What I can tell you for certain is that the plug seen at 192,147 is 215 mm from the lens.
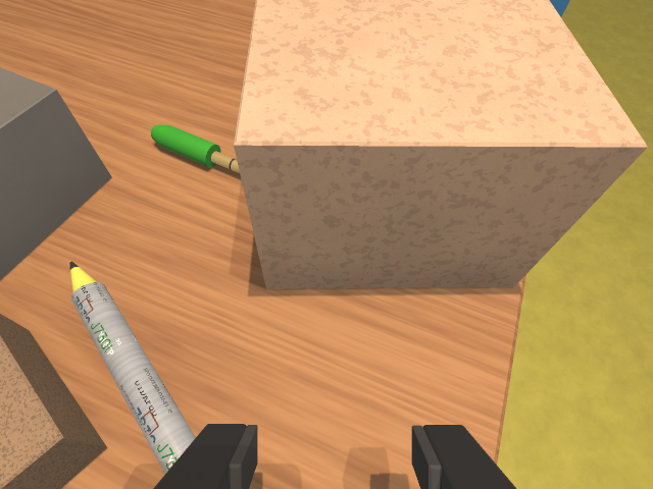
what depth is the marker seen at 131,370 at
147 mm
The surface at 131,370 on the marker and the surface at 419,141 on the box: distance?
132 mm
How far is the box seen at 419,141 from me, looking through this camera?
109 mm
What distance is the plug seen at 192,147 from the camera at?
215 mm
